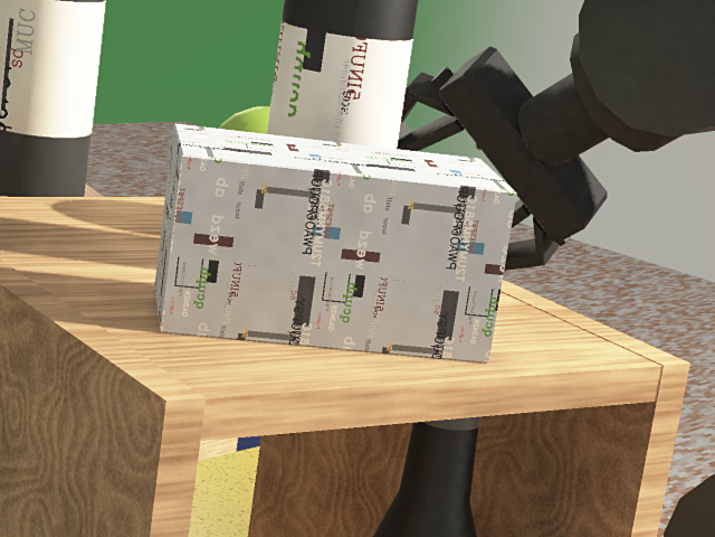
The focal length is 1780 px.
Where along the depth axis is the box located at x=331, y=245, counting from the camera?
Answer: 703 mm
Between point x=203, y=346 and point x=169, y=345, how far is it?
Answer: 14 mm
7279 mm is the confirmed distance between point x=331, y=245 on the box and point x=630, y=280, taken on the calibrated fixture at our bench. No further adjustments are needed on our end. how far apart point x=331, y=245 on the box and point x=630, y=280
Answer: 7279 mm
